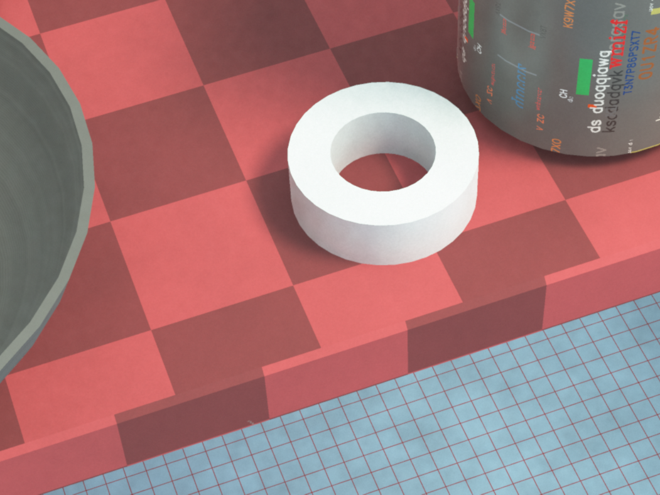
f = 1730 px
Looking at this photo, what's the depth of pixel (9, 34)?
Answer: About 50.8 cm.
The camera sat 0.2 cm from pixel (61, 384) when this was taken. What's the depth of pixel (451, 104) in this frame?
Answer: About 53.3 cm.
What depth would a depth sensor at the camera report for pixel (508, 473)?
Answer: About 156.2 cm.
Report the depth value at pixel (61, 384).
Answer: 0.2 cm can't be right. It looks like about 49.7 cm.
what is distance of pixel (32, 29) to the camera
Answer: About 58.8 cm.
